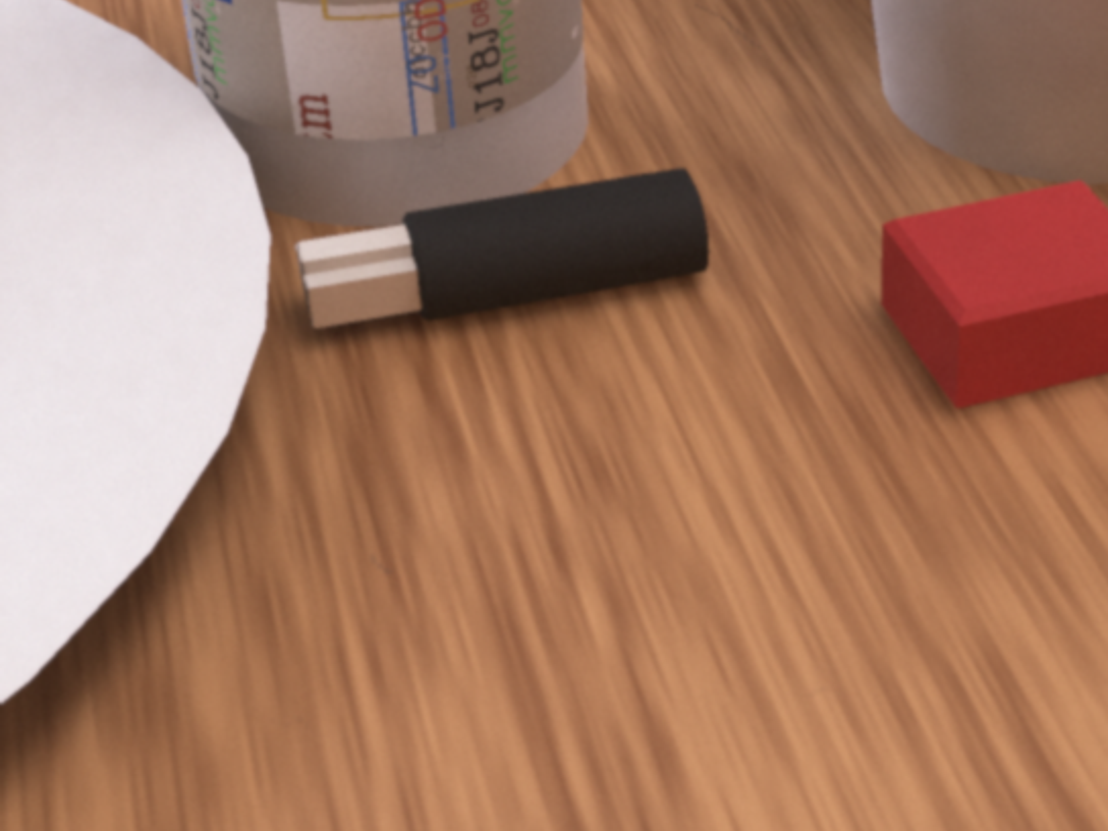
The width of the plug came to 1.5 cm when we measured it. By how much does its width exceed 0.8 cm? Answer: 0.7 cm.
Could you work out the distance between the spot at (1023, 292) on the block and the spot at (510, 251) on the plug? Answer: About 7 cm.
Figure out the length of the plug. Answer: About 5.5 cm.
